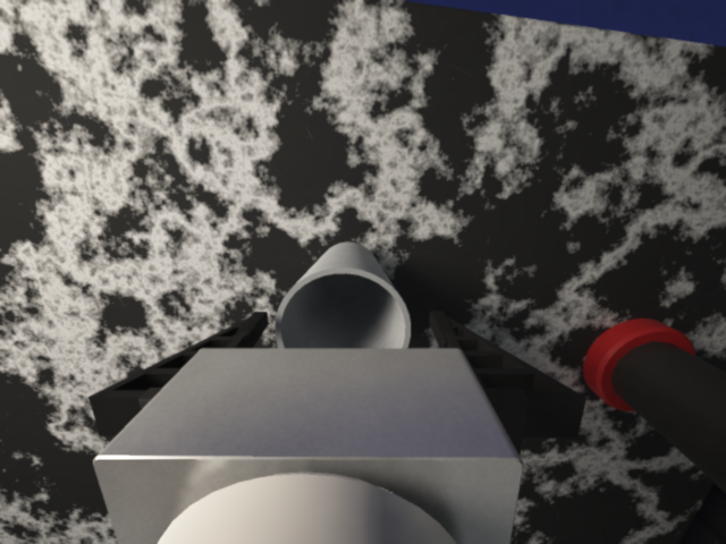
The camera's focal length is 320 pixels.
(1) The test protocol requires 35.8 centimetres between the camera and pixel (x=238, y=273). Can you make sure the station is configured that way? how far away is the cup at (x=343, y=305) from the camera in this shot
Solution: 26.1 centimetres
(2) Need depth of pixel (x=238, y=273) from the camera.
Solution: 27.3 centimetres
